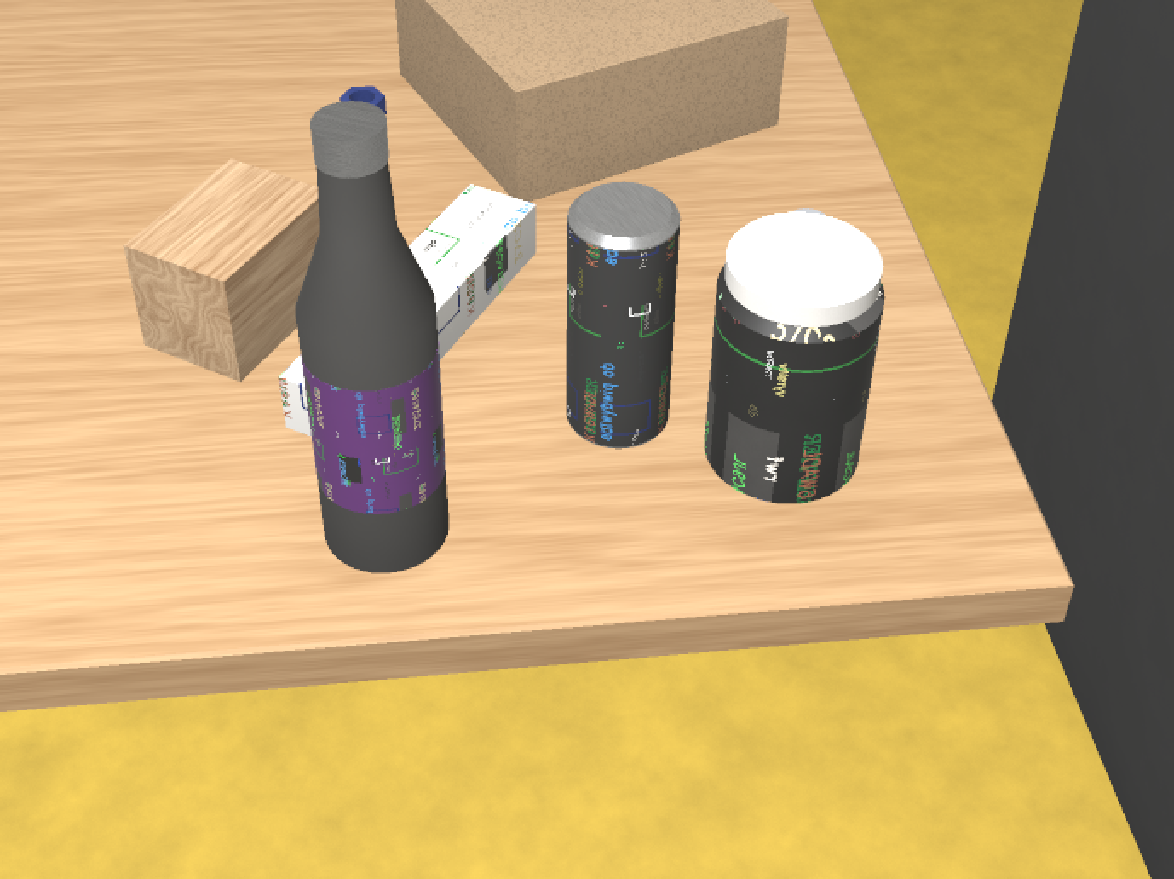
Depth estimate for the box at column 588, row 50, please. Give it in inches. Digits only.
38.9

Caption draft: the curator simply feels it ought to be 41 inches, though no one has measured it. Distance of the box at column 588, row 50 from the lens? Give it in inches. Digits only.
38.9

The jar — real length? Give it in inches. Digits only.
5.6

